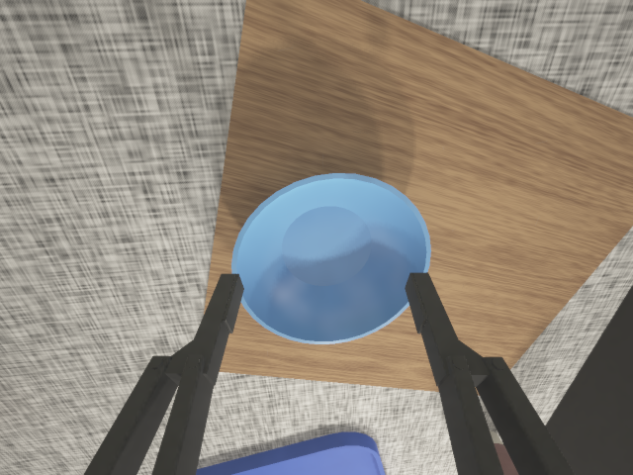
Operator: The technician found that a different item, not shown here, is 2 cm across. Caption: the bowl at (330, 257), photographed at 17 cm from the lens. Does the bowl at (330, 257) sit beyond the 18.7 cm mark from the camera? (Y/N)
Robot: N.
